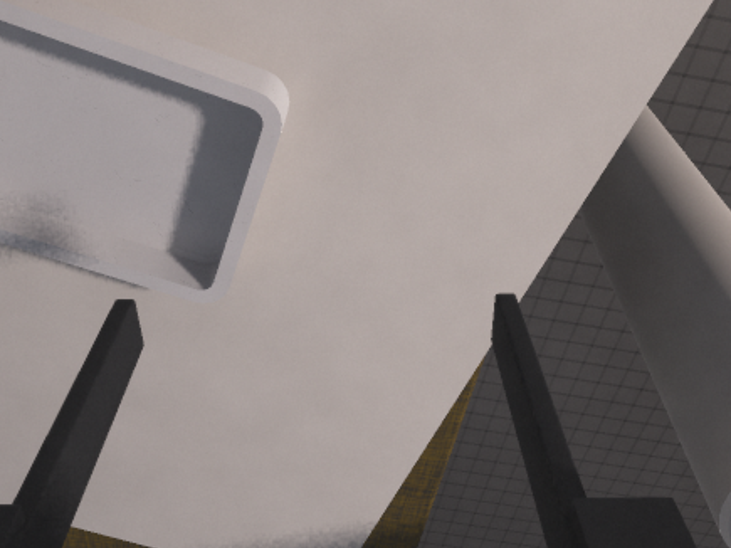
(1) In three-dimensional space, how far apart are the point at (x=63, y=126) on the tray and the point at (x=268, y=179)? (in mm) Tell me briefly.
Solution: About 73 millimeters apart.
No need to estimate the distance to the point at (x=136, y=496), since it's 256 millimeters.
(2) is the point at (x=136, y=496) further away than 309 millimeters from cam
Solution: no
